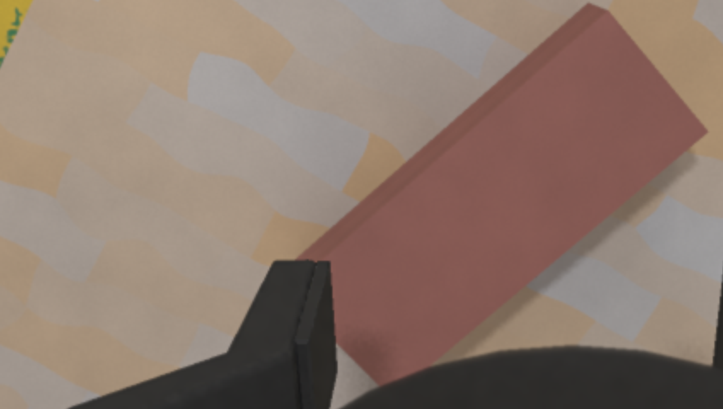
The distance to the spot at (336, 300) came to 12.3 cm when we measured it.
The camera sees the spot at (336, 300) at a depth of 12.3 cm.
